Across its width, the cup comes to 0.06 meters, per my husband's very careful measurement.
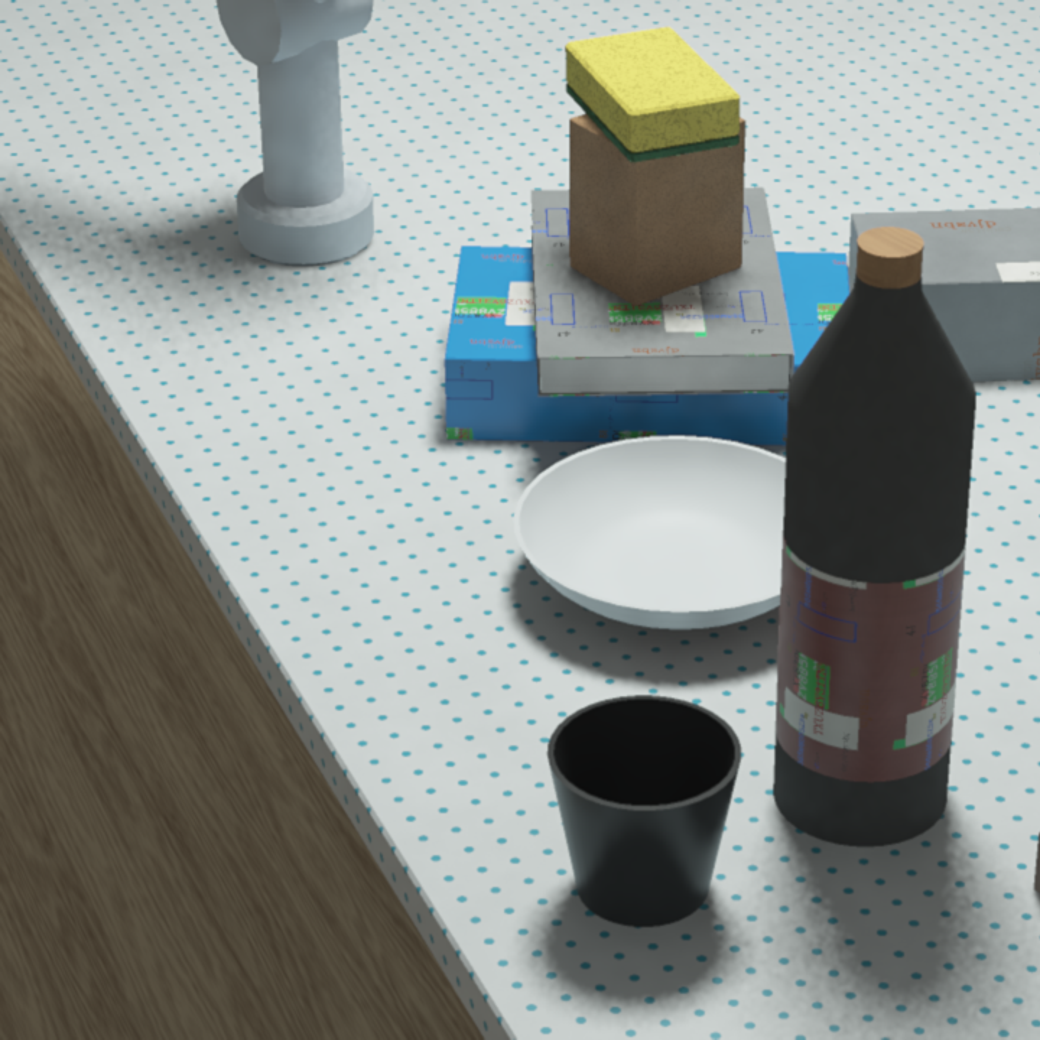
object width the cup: 0.06 meters.
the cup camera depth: 1.17 meters.
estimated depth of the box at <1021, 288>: 1.45 meters.
